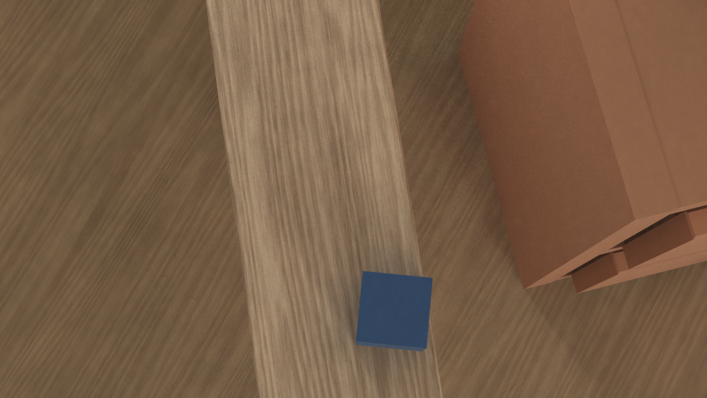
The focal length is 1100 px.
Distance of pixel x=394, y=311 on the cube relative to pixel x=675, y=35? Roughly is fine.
about 16 cm

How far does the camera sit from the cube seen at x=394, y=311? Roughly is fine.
about 46 cm

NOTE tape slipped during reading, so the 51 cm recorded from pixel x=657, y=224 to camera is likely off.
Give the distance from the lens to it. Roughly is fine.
about 49 cm

